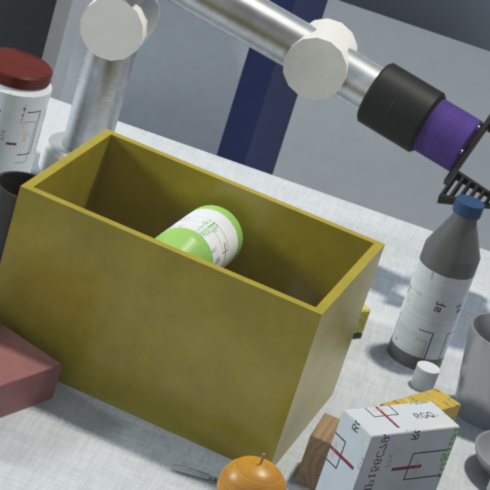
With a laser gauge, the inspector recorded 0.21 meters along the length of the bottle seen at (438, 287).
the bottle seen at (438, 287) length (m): 0.21
